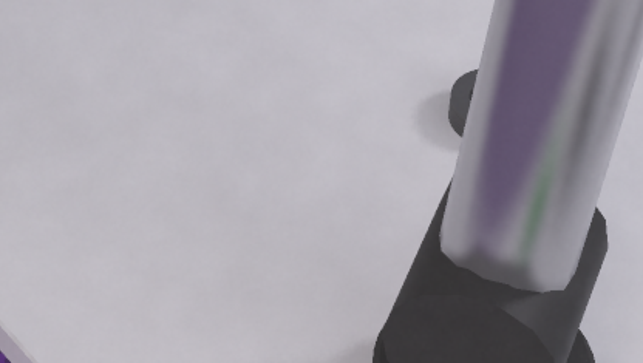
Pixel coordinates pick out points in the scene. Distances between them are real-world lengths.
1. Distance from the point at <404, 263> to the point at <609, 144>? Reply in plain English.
The distance from the point at <609, 144> to the point at <404, 263> is 29.5 centimeters.
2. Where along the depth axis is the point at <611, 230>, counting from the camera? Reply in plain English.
The distance between the lens and the point at <611, 230> is 142 centimeters.
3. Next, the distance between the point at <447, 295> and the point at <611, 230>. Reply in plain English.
As the crow flies, the point at <447, 295> to the point at <611, 230> is 27 centimeters.
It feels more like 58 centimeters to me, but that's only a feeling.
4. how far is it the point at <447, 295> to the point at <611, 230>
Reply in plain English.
The direct distance between the point at <447, 295> and the point at <611, 230> works out to 27 centimeters.
